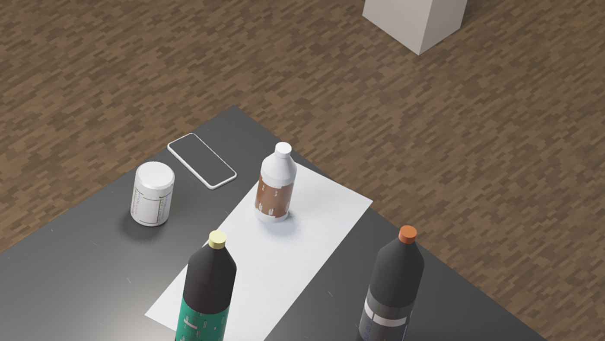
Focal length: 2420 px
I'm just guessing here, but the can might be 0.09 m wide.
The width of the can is 0.07 m.
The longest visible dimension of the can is 0.13 m.
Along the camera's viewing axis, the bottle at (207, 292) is 4.27 m out.
